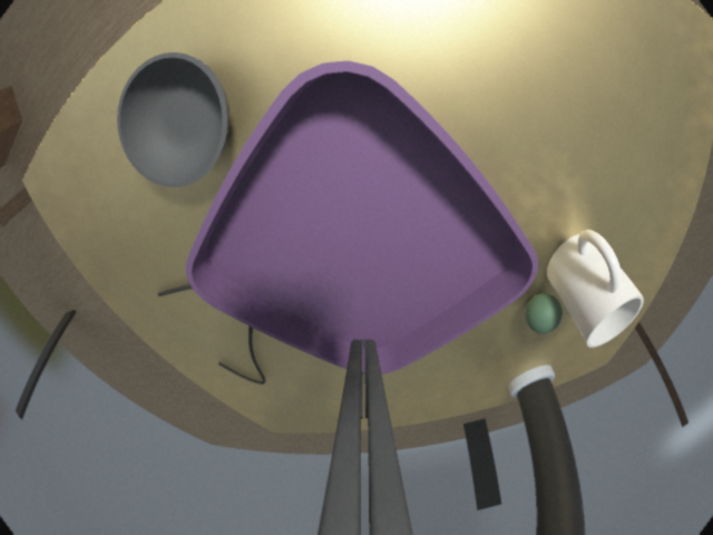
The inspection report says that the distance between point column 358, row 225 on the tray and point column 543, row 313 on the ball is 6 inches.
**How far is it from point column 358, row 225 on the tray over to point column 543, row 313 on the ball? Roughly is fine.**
6 inches.

